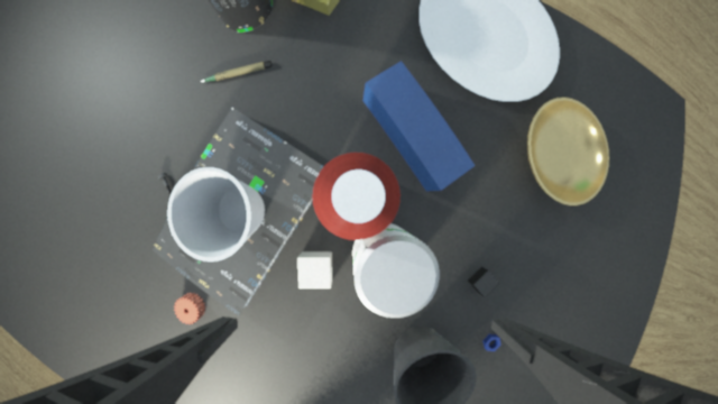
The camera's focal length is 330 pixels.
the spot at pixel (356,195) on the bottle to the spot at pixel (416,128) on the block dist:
0.144 metres
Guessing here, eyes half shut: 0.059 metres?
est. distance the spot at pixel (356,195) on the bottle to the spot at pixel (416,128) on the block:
0.144 metres
